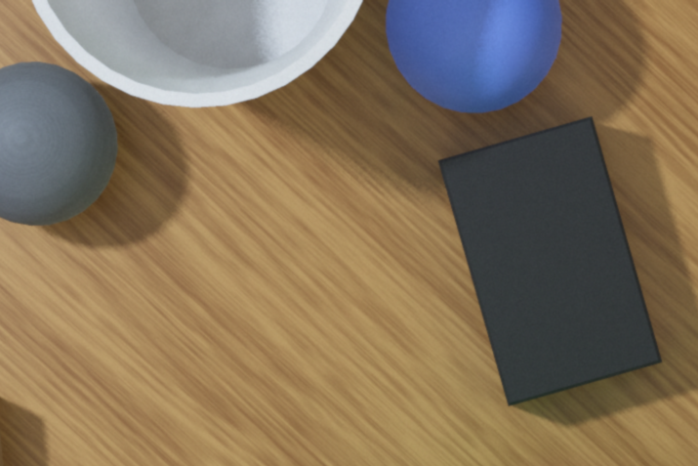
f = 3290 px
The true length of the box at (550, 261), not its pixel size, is 6.2cm.
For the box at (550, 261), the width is 3.9cm.
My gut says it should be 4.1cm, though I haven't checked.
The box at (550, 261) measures 3.9cm across.
